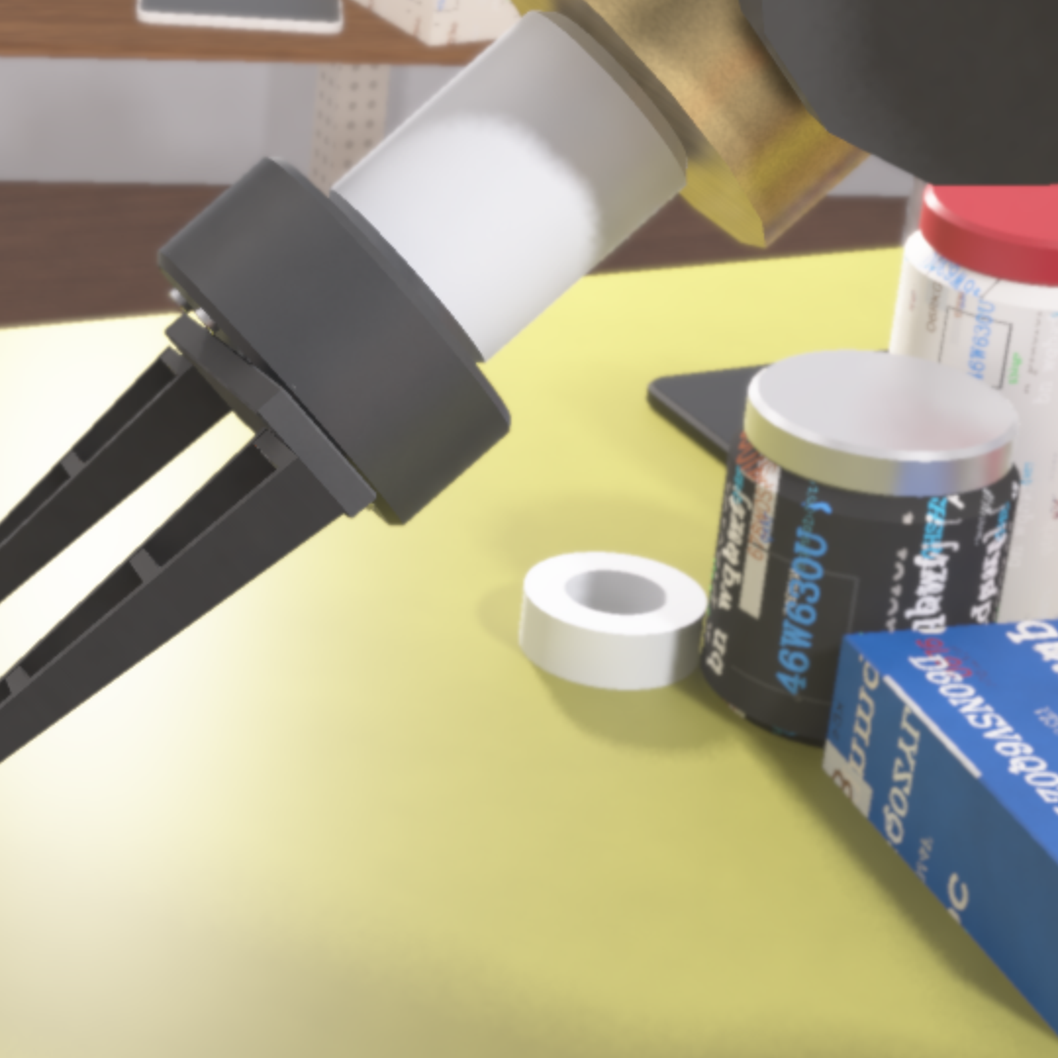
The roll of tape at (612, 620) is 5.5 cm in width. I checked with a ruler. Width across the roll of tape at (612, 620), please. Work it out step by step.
Actual size ≈ 5.5 cm (as stated)
Answer: 5.5 cm
